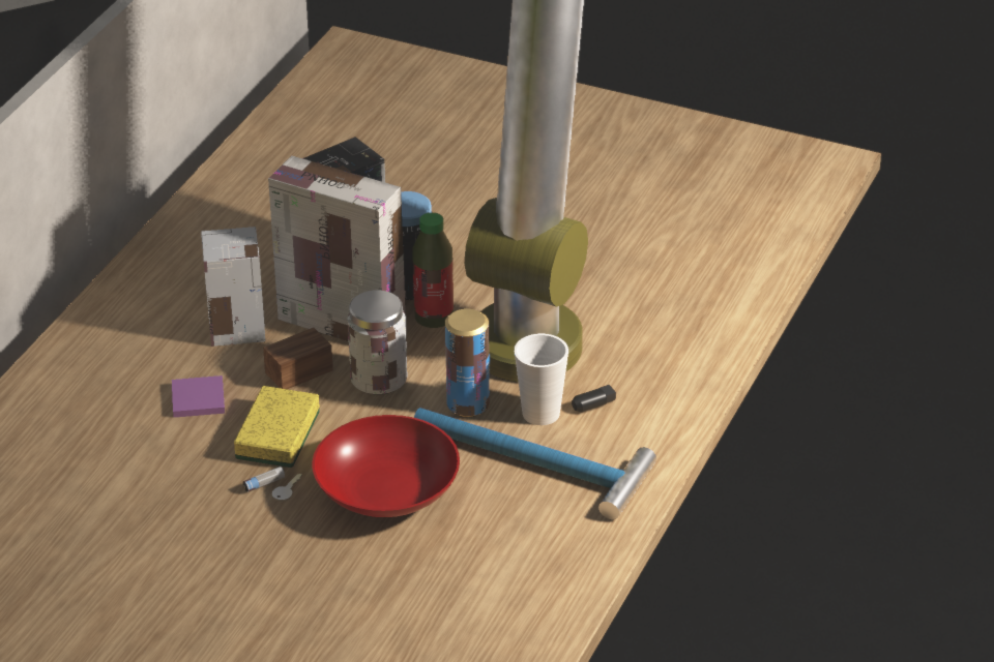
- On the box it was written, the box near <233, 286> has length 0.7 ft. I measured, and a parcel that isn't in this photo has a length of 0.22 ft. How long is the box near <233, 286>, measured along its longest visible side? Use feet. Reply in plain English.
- From what you told me, 0.7 ft.
